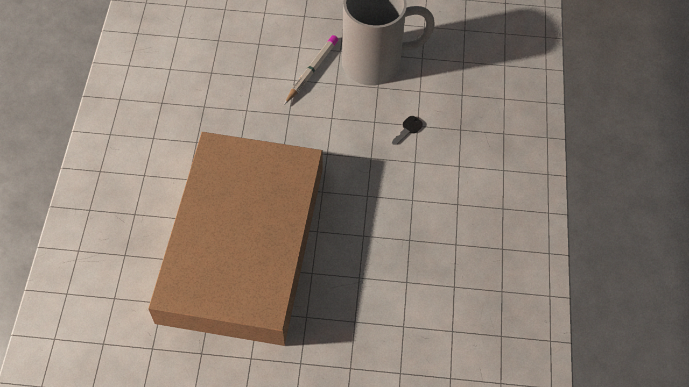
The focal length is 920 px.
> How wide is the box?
0.139m
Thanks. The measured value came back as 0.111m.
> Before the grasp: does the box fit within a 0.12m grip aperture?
yes
